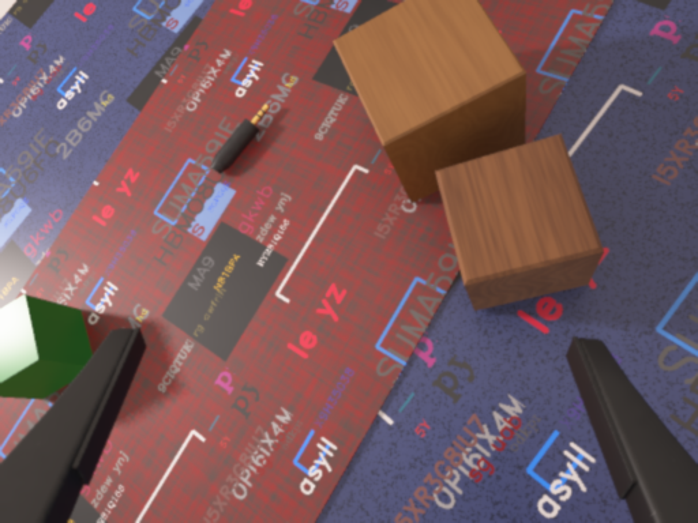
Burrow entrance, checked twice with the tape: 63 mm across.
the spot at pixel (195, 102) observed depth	318 mm
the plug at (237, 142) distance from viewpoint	288 mm
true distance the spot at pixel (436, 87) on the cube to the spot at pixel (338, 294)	106 mm
